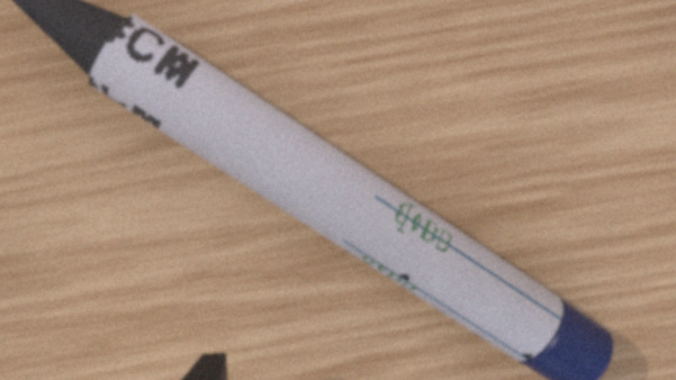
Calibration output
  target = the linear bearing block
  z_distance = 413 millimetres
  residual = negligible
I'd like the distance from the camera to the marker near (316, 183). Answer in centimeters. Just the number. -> 11.1
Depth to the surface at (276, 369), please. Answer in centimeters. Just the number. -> 13.2
